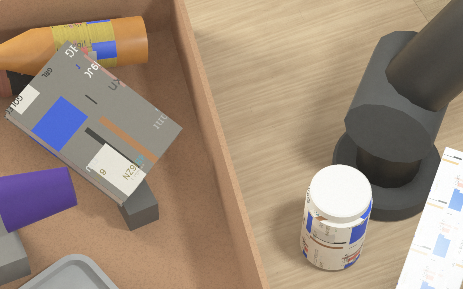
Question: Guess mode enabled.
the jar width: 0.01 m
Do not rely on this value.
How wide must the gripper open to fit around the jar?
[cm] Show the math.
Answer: Distance: about 143.3 cm
Endpoints: (304, 212), (368, 222)
Span in pixels = sqrt((368 - 304)^2 + (222 - 212)^2) = 65 px
Focal length: about 1260 px
Physical span = distance * span in pixels / focal length = 143.3 * 65 / 1260 = 7.4 cm
